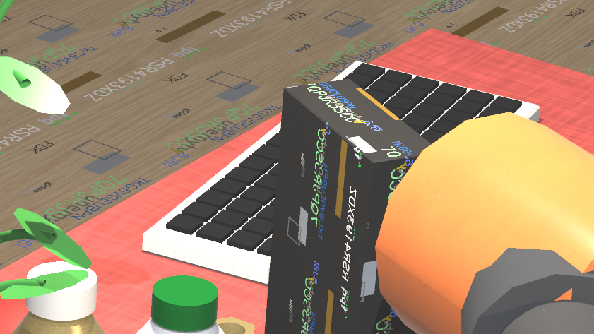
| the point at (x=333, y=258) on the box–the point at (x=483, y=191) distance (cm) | 20.8 |
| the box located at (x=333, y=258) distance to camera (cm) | 137.3 |
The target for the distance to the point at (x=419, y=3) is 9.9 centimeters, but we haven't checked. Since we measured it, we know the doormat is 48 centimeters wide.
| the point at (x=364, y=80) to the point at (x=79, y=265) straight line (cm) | 77.1 |
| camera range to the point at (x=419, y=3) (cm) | 394.3 |
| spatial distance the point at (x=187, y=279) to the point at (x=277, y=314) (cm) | 15.9 |
